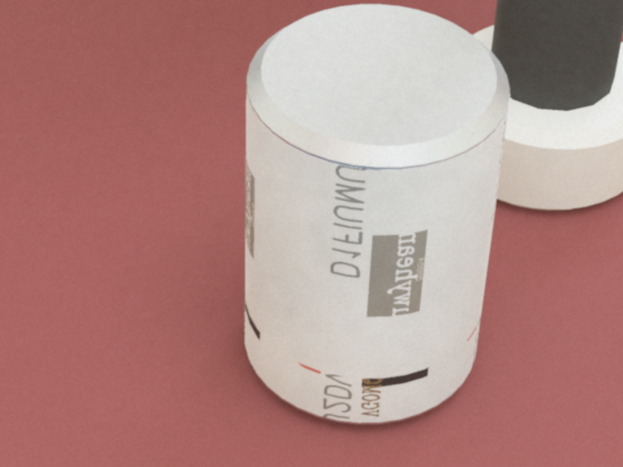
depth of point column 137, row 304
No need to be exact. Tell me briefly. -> 23 inches from the camera.
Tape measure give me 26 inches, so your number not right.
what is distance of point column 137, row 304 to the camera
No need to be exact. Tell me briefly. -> According to the information above, 26 inches.
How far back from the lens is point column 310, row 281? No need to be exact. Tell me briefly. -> The depth is 23 inches.
